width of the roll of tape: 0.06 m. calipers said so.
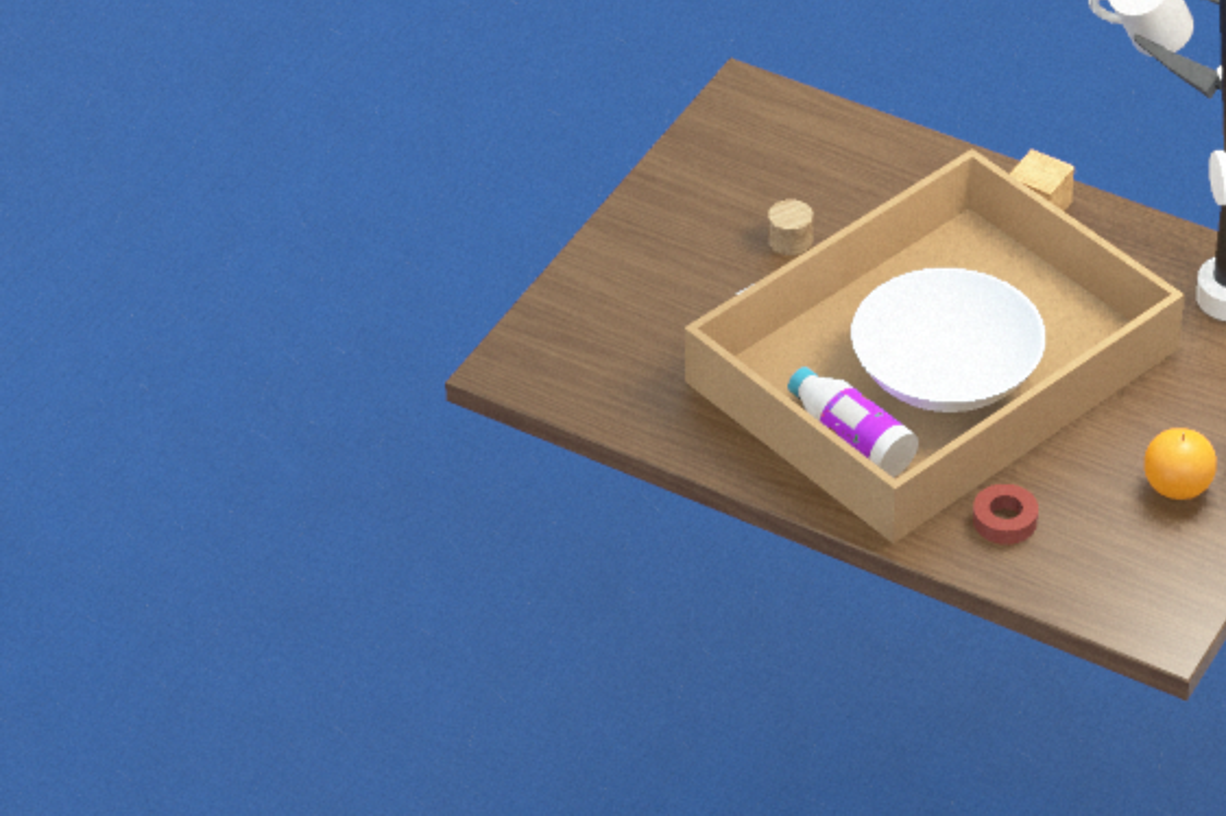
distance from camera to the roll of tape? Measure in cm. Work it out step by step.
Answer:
True span = 6.0 cm (from the question)
Opposite edges: (974, 514), (1037, 514)
Apparent span = 1037 - 974 = 63 px
Focal length ≈ 3900 px
Depth = focal length · true span / apparent span = 3900 · 6.0 / 63 = 371.4 cm
